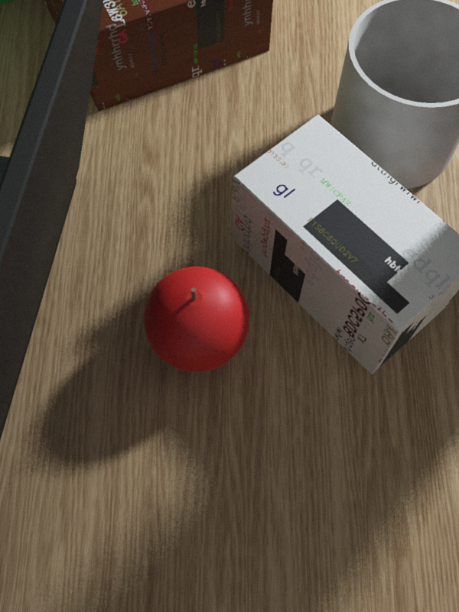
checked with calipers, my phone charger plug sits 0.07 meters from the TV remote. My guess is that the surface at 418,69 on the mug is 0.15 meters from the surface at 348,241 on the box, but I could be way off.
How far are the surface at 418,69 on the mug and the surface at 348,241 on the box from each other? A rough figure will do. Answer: 0.18 meters
